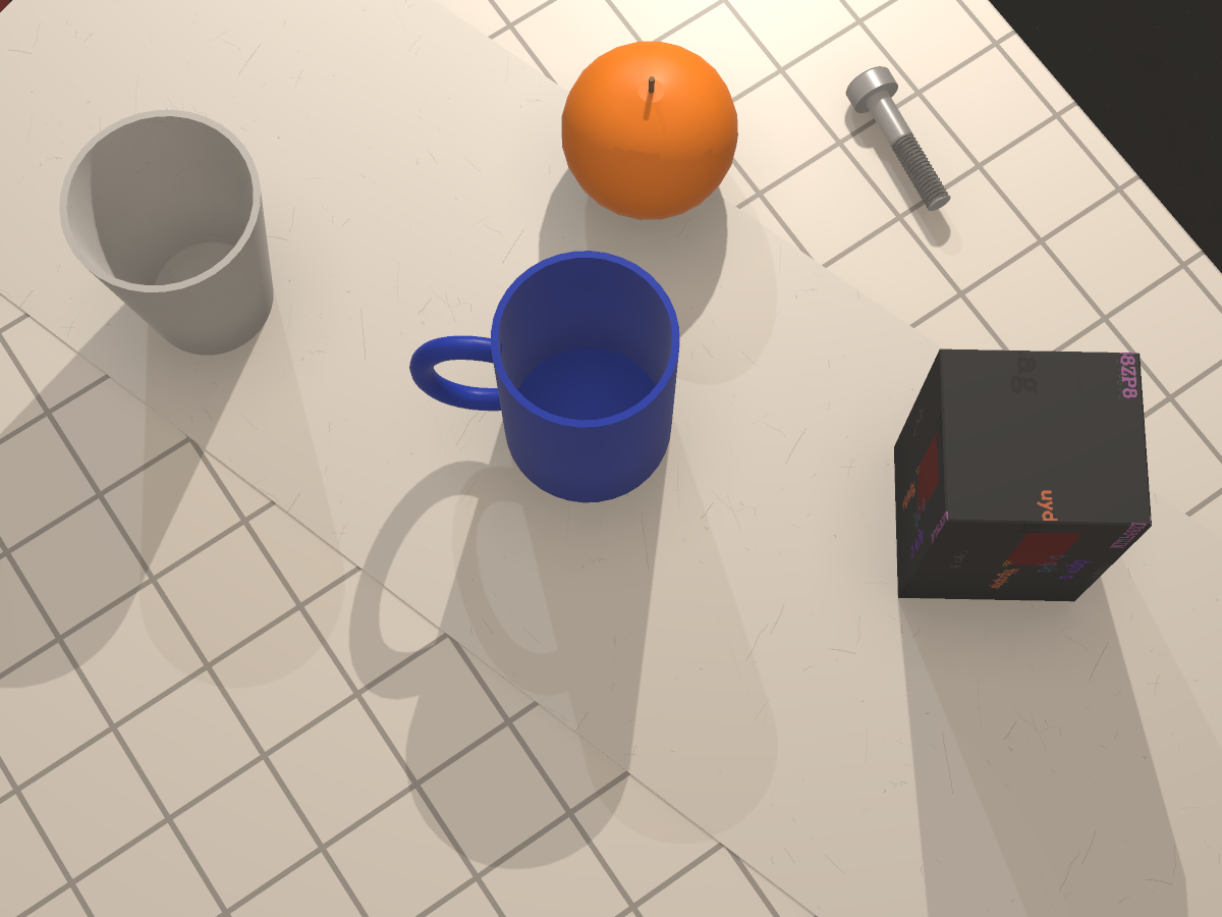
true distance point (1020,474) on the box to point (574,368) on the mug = 22.4 centimetres.
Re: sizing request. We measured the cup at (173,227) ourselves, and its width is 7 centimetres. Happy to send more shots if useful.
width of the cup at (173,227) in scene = 7 centimetres.
